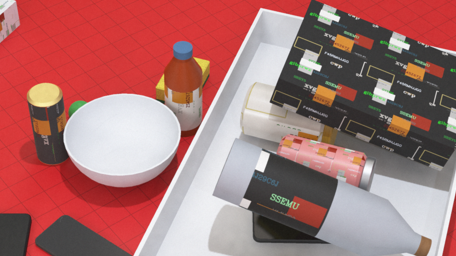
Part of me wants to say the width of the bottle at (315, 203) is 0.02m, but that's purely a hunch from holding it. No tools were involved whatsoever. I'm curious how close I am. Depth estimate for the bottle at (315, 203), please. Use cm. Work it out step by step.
Real size: about 8.6 cm
Edge pixels: (314, 236), (338, 179)
Size in the image = sqrt((338 - 314)^2 + (236 - 179)^2) = 62 px
Focal length: about 920 px
Distance from the camera = focal length * real size / size in the image = 920 * 8.6 / 62 = 127.6 cm
